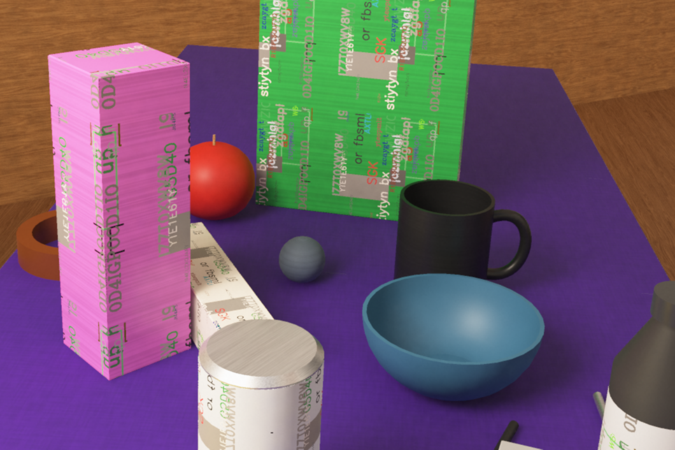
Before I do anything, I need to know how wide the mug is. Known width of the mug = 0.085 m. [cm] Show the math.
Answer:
True size ~ 8.5 cm, as given
So the width is 8.5 cm.
